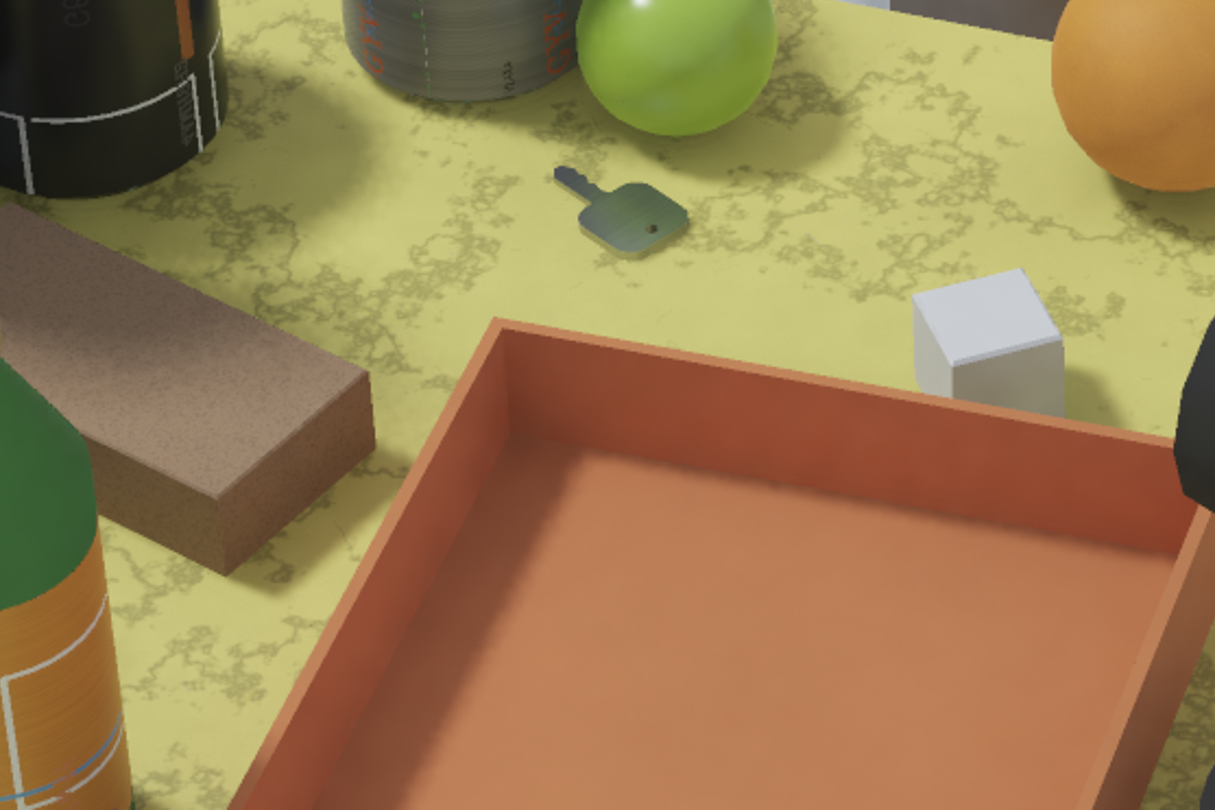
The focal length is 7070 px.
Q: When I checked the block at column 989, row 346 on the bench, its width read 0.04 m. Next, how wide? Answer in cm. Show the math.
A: True size ≈ 4.0 cm, as given
There's nothing to calculate: the width is 4.0 cm.
